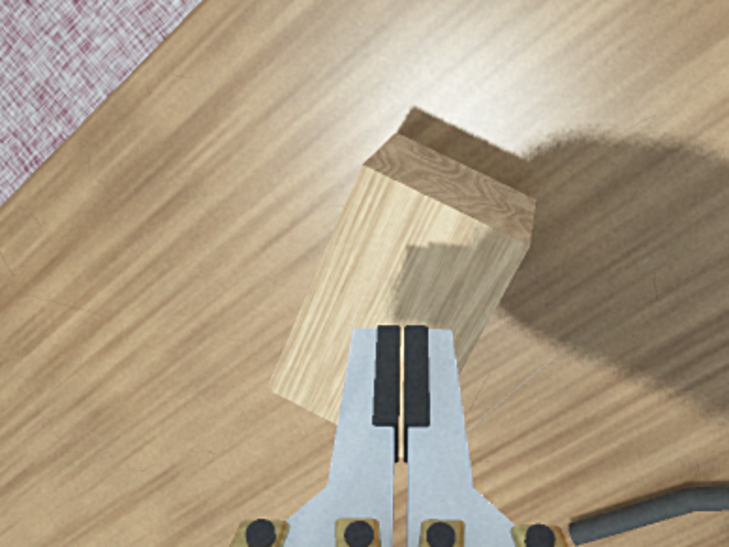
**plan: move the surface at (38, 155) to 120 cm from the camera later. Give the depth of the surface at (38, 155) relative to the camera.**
101.8 cm

